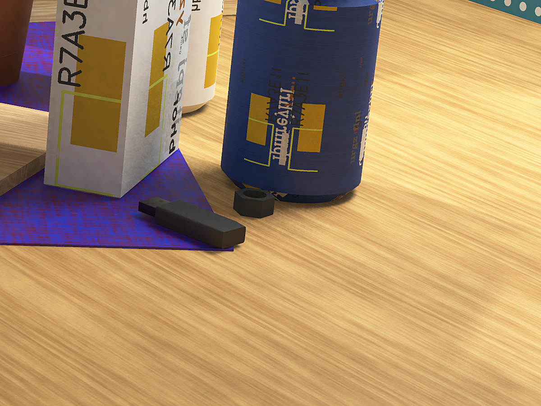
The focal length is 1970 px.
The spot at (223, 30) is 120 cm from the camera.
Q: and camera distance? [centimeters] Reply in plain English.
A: You said it's 120 cm.
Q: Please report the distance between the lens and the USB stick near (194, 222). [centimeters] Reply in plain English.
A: The depth is 82.9 cm.
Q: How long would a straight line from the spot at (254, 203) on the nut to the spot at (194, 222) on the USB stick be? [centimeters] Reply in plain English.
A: Straight line: 4.7 cm.
